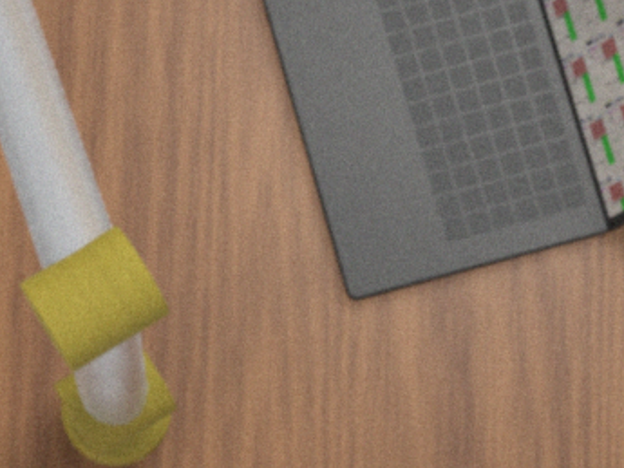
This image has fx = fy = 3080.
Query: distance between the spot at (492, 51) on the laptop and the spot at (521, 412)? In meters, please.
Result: 0.28 m
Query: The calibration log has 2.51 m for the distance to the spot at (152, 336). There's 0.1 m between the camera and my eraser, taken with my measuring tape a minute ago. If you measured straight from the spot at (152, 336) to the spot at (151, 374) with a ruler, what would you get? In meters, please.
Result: 0.15 m
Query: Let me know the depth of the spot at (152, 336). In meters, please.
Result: 2.51 m
